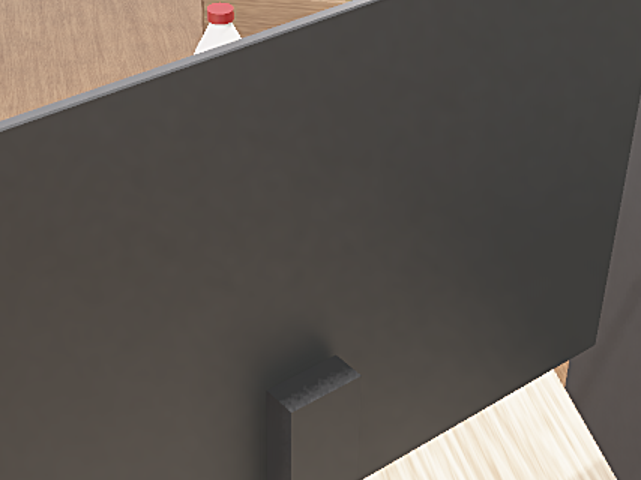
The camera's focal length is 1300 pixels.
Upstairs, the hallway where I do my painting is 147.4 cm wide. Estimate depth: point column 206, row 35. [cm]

146.2 cm

